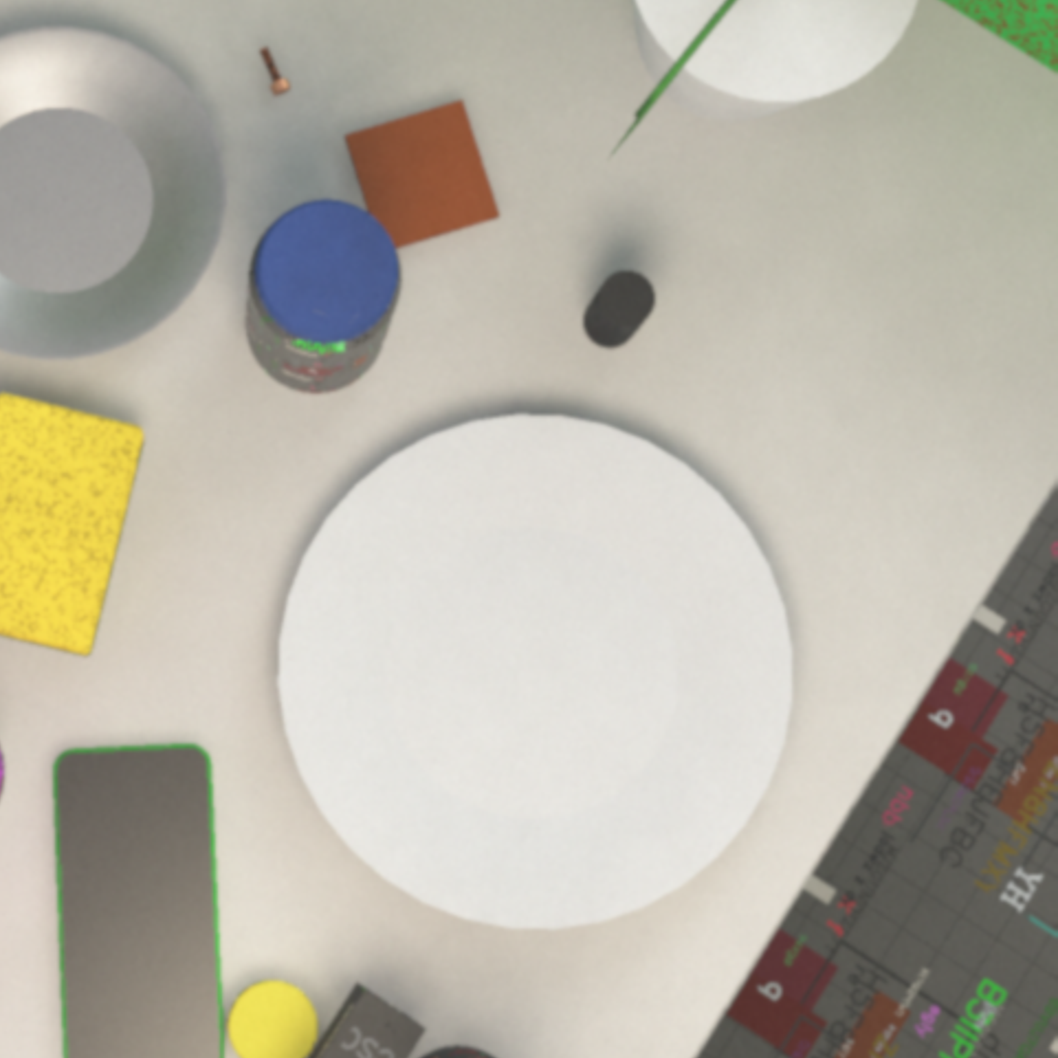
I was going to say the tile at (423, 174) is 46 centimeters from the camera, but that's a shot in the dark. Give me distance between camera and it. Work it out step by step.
Actual size ≈ 5.9 cm
Edge pixels: (363, 193), (479, 158)
Size in pixels = √((479 - 363)² + (193 - 158)²) = 121 px
Focal length ≈ 3080 px
Distance from the camera = focal length · actual size / size in pixels = 3080 · 5.9 / 121 = 150.2 cm
